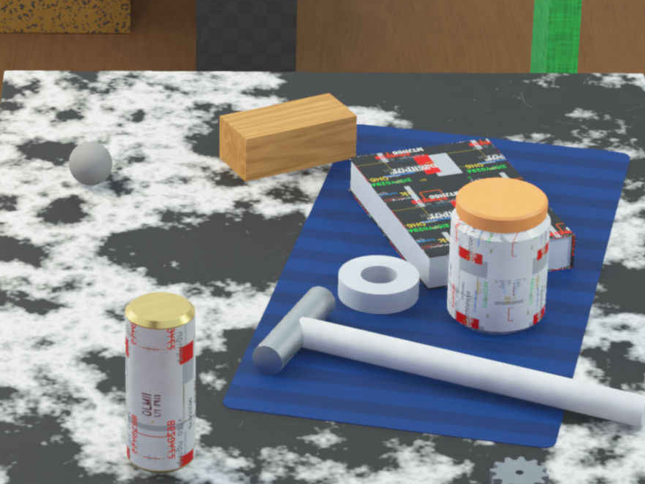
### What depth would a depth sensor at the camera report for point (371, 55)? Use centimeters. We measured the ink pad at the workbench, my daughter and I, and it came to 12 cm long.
480

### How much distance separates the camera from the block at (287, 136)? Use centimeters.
269

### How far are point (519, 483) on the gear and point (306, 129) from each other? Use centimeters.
59

